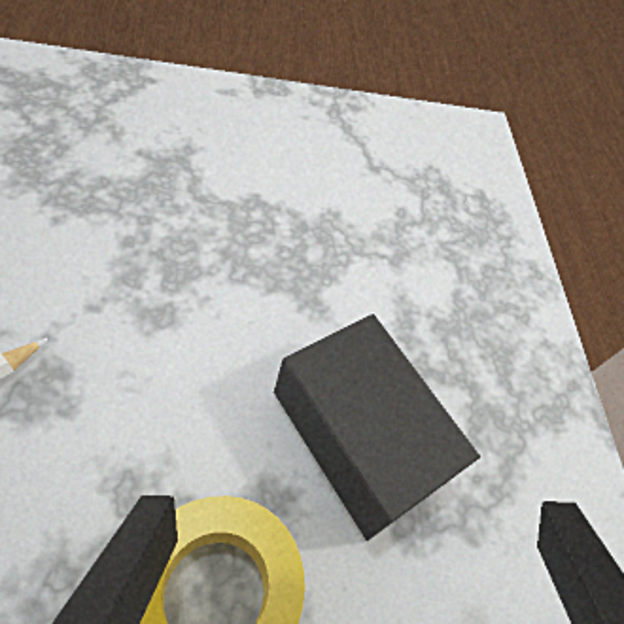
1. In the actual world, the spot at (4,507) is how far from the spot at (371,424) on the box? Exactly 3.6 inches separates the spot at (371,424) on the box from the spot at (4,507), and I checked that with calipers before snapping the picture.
3.6 inches.
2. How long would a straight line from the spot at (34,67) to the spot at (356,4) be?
48.6 inches.
